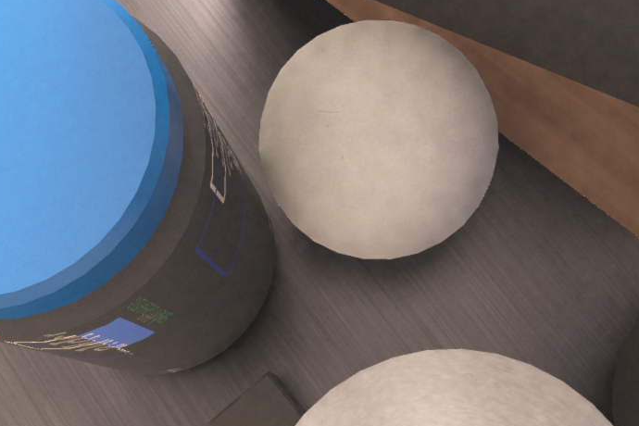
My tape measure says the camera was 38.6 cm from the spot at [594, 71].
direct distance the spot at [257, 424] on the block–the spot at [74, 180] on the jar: 15.7 cm
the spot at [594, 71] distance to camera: 38.6 cm
